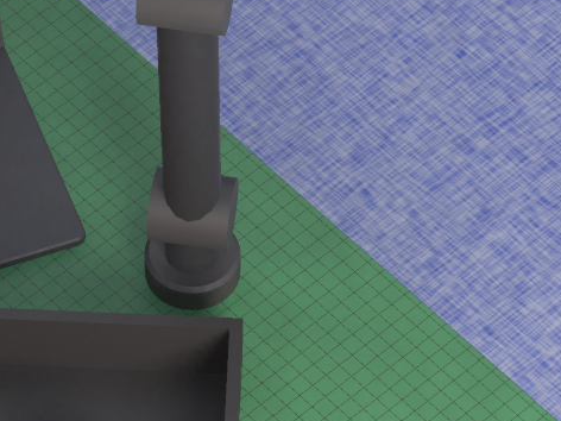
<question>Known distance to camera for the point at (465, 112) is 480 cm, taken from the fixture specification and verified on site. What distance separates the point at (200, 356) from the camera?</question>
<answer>373 cm</answer>
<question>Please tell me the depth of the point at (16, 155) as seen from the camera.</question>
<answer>389 cm</answer>
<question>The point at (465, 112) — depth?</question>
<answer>480 cm</answer>
